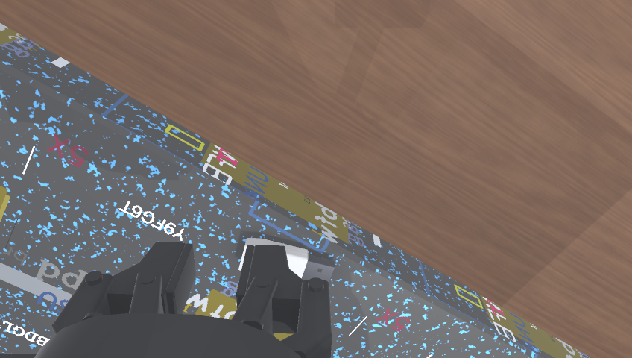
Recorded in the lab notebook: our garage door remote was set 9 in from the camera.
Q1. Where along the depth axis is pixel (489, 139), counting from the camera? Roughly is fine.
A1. Pixel (489, 139) sits about 35 in away.

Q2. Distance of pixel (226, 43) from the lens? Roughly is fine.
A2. It's roughly 33 in from the lens.

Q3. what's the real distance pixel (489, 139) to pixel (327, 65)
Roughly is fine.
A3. 13 in

